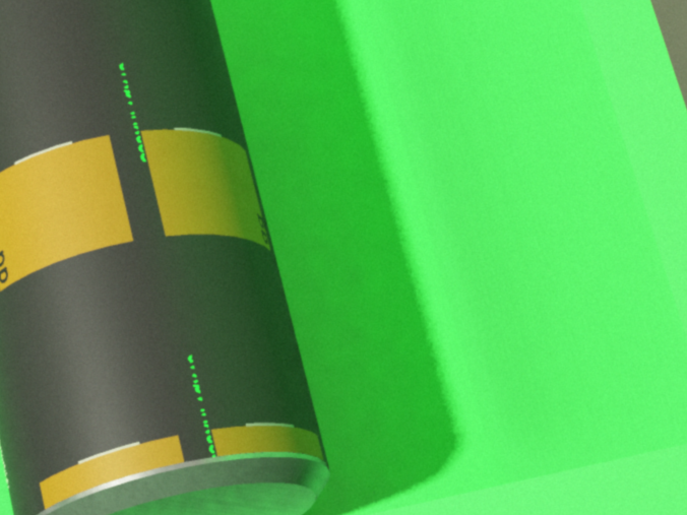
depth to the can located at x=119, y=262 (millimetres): 424
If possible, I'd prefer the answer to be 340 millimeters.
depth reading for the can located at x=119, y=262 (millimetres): 424
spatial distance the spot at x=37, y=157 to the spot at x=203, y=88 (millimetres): 40
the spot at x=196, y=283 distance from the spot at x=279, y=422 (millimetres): 32
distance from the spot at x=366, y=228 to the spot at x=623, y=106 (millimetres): 175
